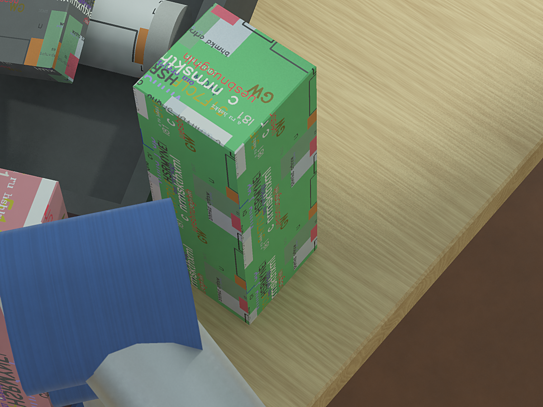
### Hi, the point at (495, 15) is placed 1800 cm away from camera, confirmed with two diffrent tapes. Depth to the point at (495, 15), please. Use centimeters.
It looks closer to 113 cm, so I'd double-check that 1800 cm.

